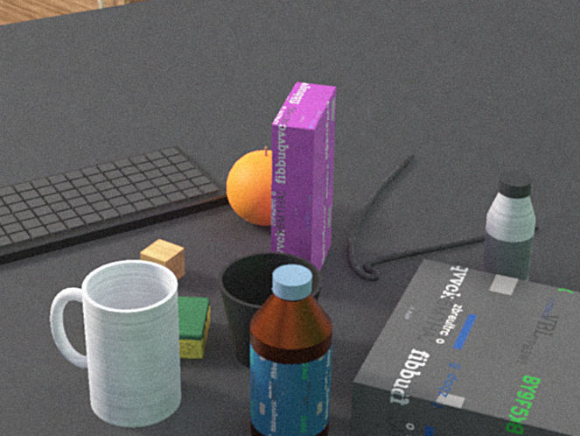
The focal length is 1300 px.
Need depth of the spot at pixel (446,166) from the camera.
Approximately 58.4 inches

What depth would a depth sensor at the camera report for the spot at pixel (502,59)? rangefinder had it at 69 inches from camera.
69 inches

